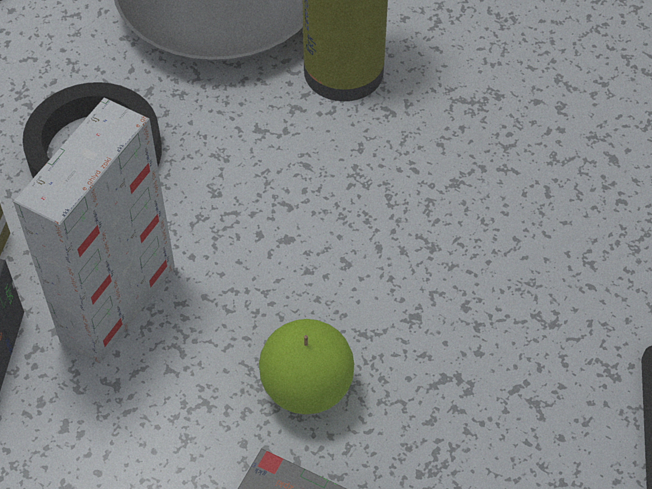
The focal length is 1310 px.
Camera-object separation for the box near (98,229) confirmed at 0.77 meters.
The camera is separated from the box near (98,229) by 0.77 meters.
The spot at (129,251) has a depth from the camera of 0.82 meters.
